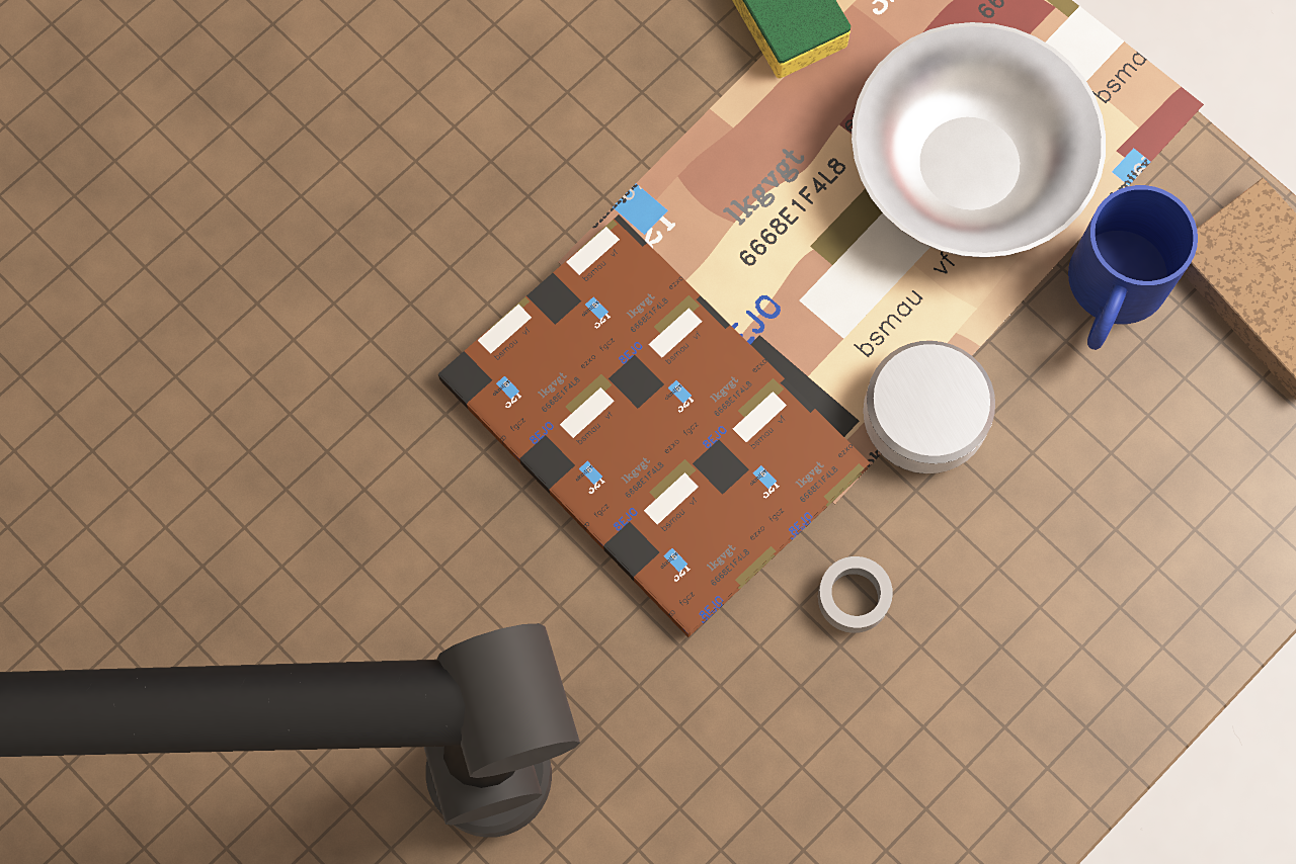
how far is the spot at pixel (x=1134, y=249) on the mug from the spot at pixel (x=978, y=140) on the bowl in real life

Approximately 13 centimetres

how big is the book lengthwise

Approximately 25 centimetres

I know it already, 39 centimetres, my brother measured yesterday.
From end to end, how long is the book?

39 centimetres

